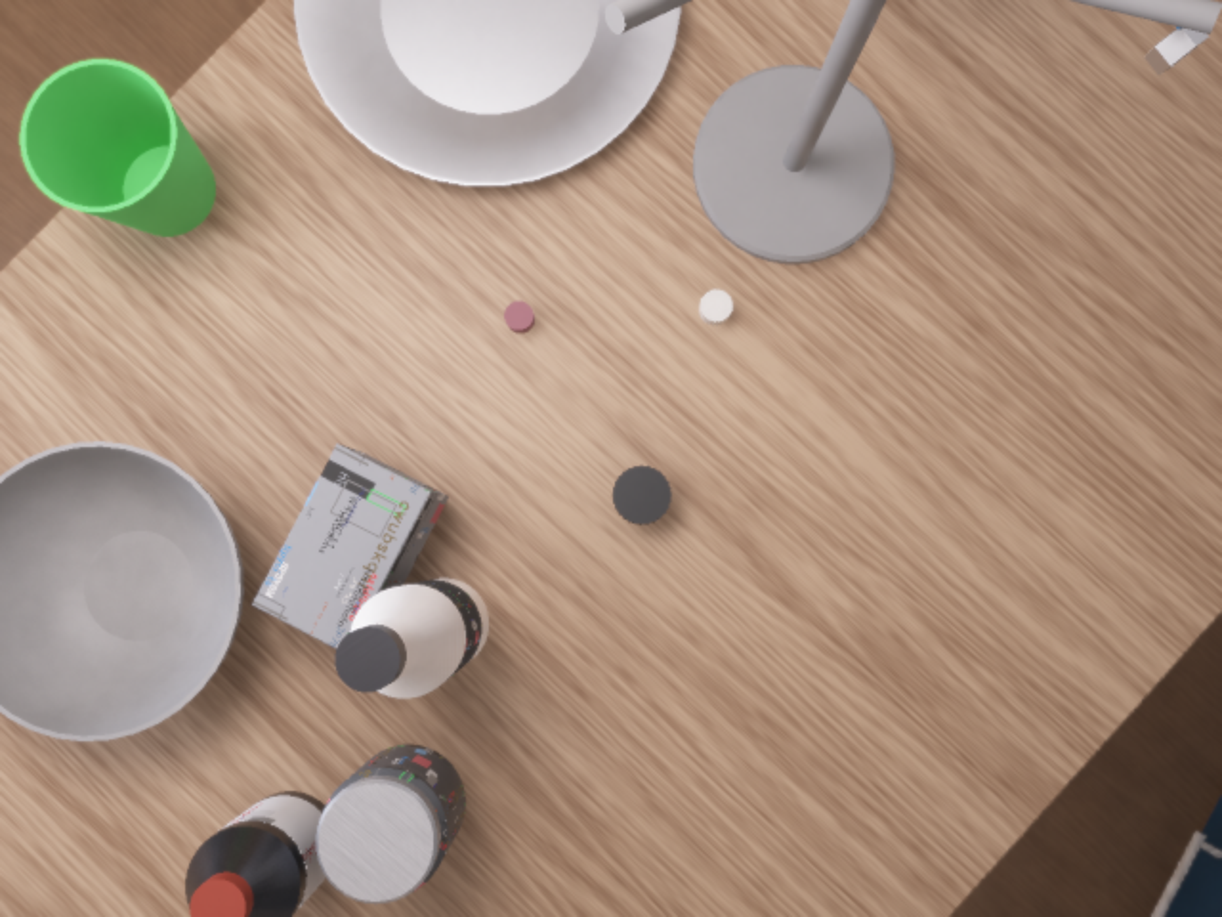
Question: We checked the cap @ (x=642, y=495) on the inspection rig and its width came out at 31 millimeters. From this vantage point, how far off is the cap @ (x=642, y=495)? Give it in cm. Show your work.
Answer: Actual size ≈ 3.1 cm (as stated)
Endpoints: (613, 494), (671, 494)
Apparent size = 671 - 613 = 58 px
Focal length ≈ 1160 px
Depth = focal length · actual size / apparent size = 1160 · 3.1 / 58 = 62.0 cm
